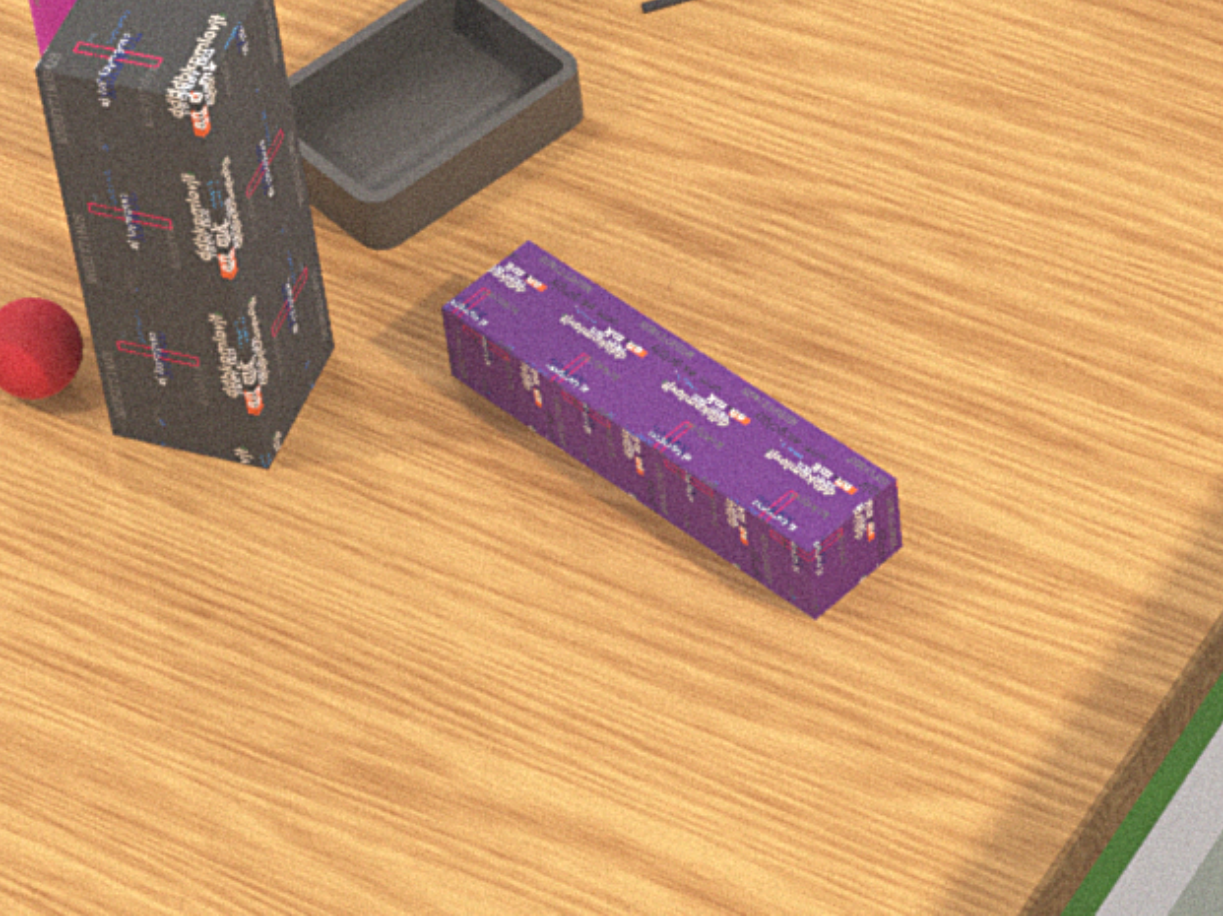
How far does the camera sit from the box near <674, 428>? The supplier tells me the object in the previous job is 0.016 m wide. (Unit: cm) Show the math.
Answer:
Physical span ≈ 6.0 cm
Endpoints: (627, 493), (716, 361)
Span in pixels = √((716 - 627)² + (493 - 361)²) = 159 px
Focal length ≈ 6070 px
Depth = focal length · physical span / span in pixels = 6070 · 6.0 / 159 = 229.1 cm
